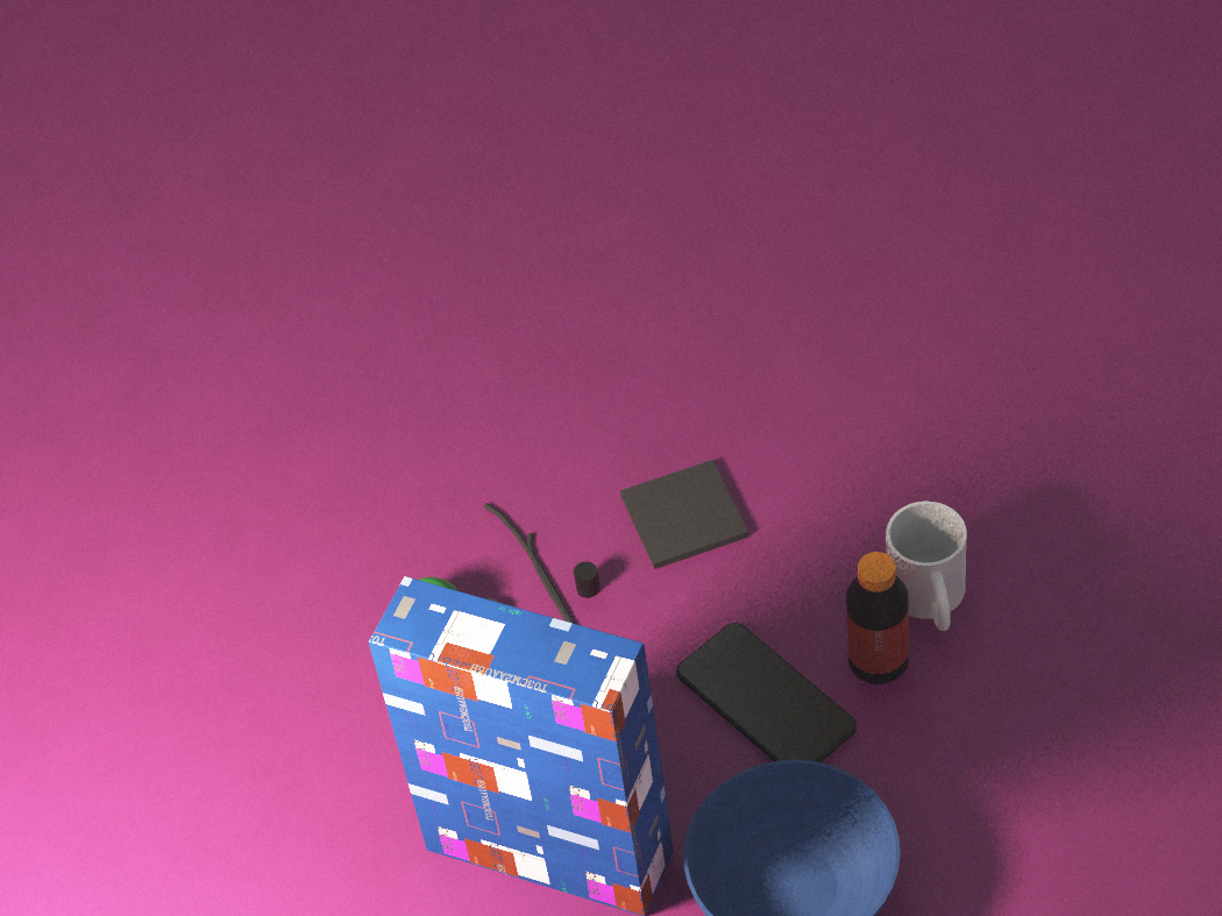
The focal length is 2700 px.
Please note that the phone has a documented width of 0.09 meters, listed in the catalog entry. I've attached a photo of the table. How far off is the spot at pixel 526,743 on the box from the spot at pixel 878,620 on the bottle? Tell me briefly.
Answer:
Straight line: 0.42 meters.
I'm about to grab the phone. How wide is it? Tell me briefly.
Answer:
Using the given value, 0.09 meters.
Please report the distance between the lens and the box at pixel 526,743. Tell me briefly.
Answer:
That's 2.39 meters.
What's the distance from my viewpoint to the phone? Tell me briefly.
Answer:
It's 2.71 meters away.
